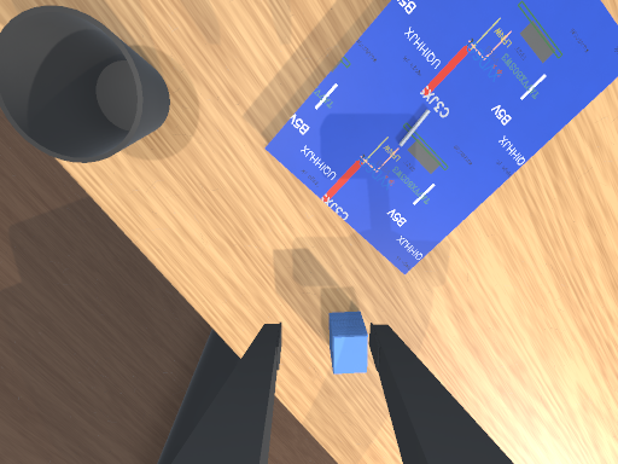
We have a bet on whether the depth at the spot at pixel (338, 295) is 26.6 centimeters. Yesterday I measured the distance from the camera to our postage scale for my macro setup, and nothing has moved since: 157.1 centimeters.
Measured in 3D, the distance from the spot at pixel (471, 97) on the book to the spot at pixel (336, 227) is 14.8 centimeters.
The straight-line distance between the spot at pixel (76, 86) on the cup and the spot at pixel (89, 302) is 38.3 centimeters.
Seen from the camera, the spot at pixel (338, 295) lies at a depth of 33.2 centimeters.
